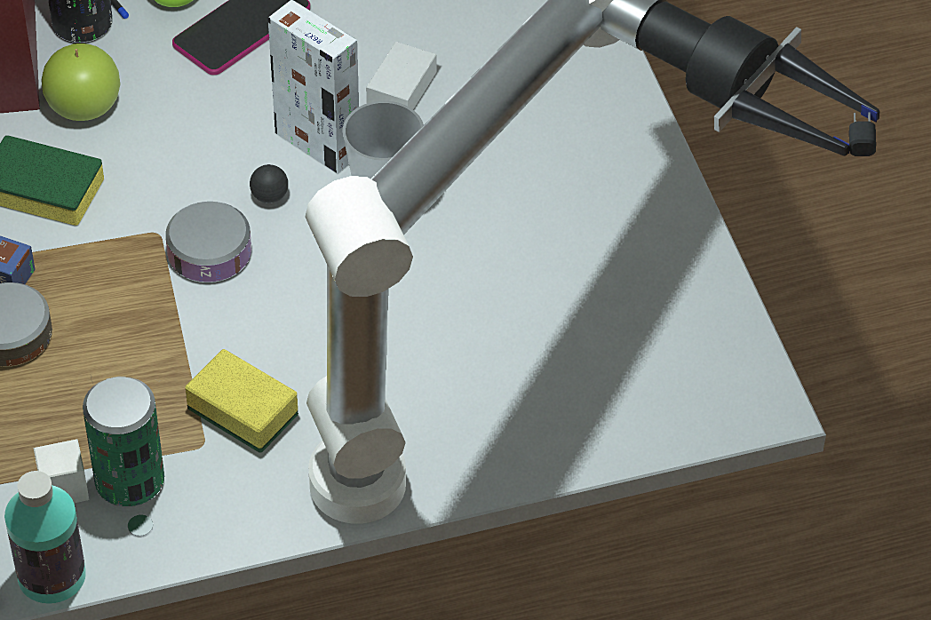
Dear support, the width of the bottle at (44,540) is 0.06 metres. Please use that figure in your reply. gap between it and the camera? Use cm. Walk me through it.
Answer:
True size = 6.0 cm (as stated)
Edges: (9, 543), (78, 530)
Apparent size = √((78 − 9)² + (543 − 530)²) = 70 px
Focal length ≈ 2680 px
Distance = focal length × true size / apparent size = 2680 × 6.0 / 70 = 229.7 cm
